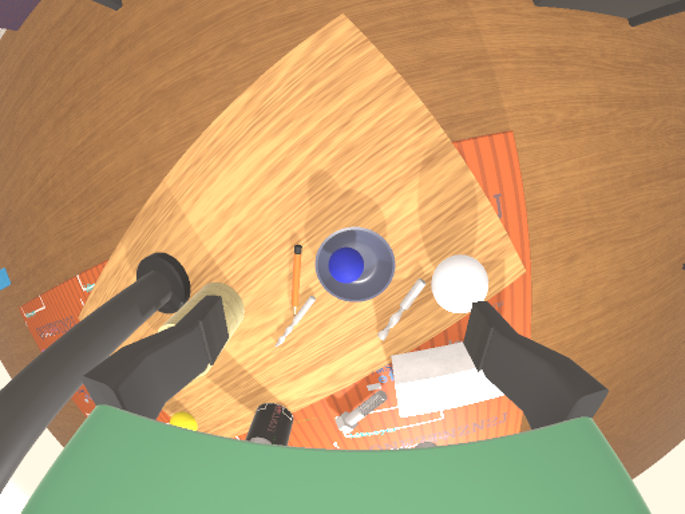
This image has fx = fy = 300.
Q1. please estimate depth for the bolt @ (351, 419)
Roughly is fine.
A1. 16 in.

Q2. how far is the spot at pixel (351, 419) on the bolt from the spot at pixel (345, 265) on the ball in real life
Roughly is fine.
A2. 11 in.

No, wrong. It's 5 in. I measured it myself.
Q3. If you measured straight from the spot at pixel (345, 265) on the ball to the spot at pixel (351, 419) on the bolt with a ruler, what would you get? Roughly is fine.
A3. 5 in.

